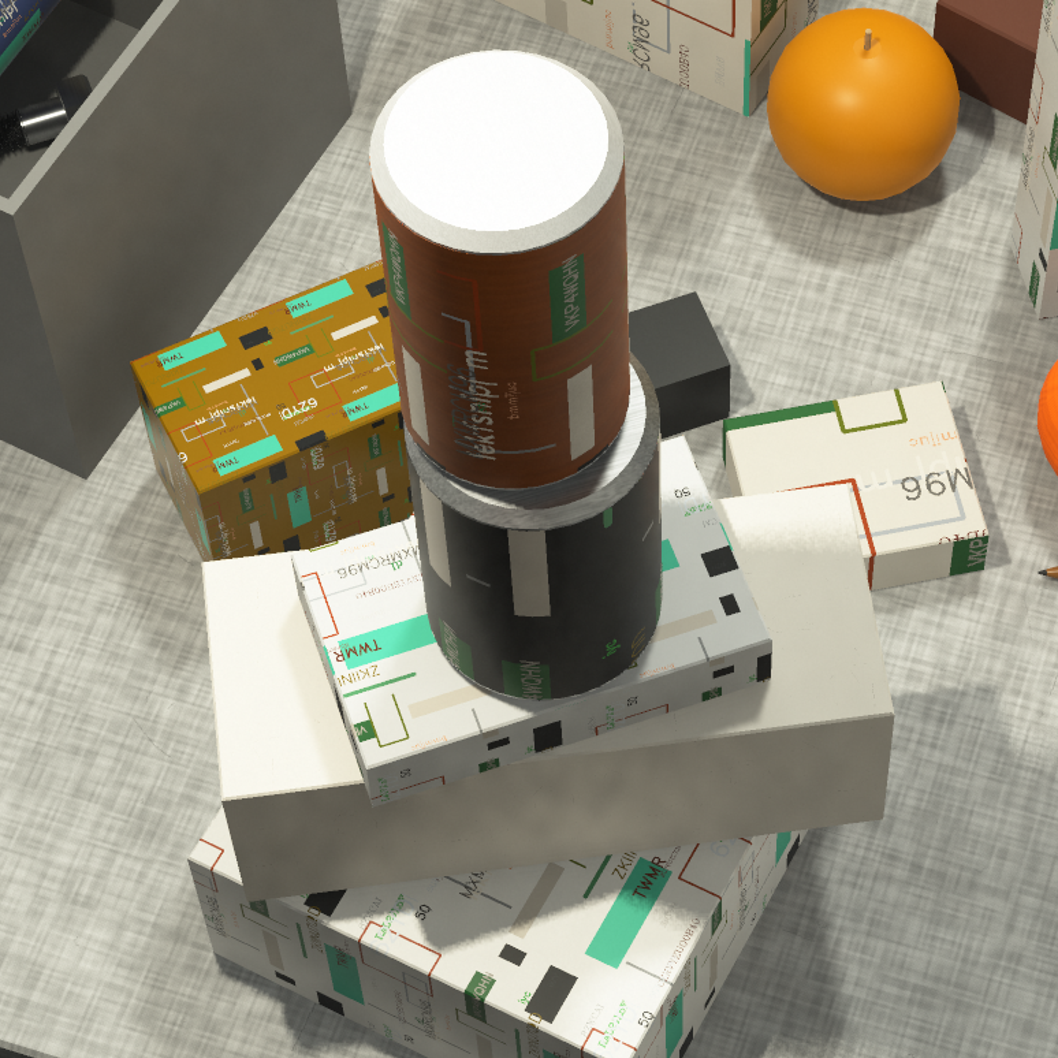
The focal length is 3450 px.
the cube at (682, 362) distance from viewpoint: 130.8 cm.
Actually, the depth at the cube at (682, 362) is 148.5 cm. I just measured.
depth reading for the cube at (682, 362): 148.5 cm.
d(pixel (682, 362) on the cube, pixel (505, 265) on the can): 48.6 cm.
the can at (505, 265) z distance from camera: 100.1 cm.
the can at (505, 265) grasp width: 7.3 cm.
